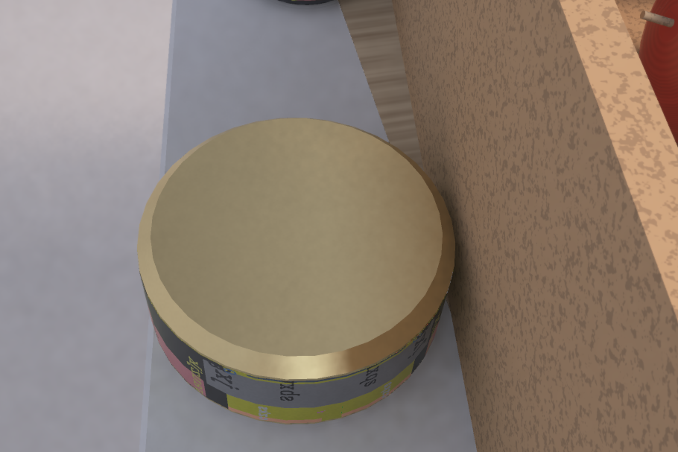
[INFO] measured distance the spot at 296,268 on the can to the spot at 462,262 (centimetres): 4.8
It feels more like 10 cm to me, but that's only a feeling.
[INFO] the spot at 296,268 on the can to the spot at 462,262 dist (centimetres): 4.8
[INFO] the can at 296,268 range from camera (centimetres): 21.9
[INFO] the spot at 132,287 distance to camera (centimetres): 95.6
